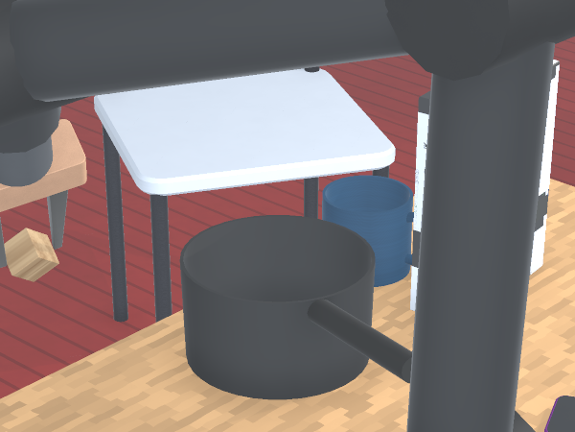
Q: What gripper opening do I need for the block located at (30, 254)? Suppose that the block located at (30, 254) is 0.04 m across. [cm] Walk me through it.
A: Actual span ≈ 4.0 cm (from the question)
So the width is 4.0 cm.
